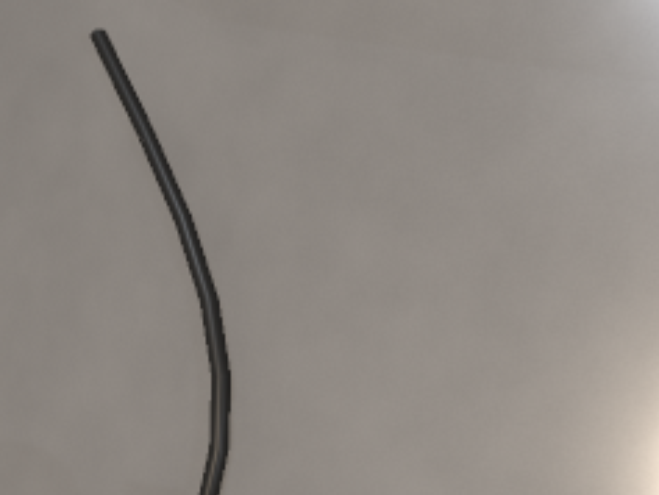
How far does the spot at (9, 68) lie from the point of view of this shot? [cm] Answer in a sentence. The distance from the camera to the spot at (9, 68) is 28.8 cm.
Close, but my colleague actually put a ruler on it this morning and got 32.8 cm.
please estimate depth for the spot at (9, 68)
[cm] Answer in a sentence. The camera sees the spot at (9, 68) at a depth of 32.8 cm.
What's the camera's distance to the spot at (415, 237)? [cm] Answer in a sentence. The spot at (415, 237) sits 23.3 cm from the camera.
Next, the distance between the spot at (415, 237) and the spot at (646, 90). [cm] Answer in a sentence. The 3D distance between the spot at (415, 237) and the spot at (646, 90) comes to 7.3 cm.
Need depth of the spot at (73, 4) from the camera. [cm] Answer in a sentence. The z-distance from the camera to the spot at (73, 4) is 31.7 cm.
